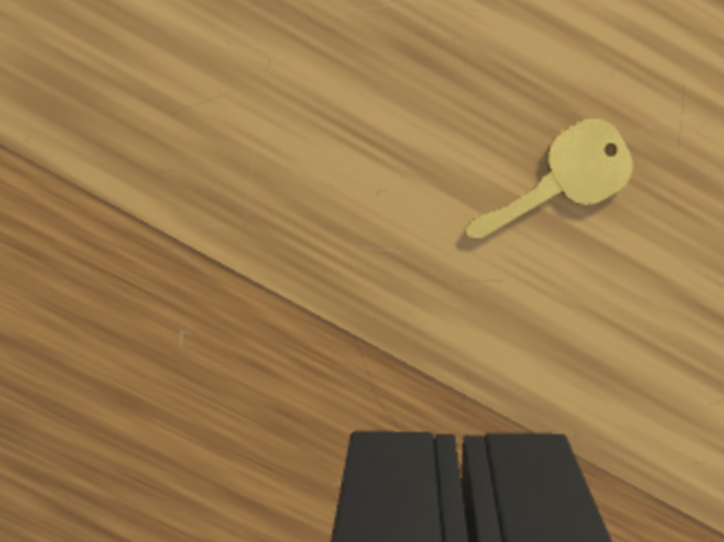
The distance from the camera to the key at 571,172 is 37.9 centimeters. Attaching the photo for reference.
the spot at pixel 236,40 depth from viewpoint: 37 centimeters.
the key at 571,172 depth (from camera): 37.9 centimeters.
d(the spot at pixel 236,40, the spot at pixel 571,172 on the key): 12.1 centimeters.
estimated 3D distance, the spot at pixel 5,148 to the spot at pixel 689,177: 23 centimeters.
